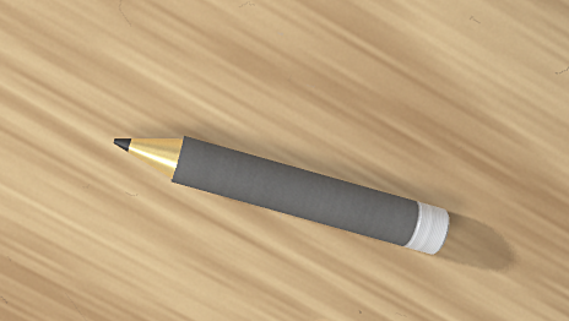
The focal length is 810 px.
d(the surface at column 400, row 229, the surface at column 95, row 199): 10 centimetres
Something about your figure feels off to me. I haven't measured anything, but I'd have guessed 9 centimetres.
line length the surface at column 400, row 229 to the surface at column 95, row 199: 10 centimetres
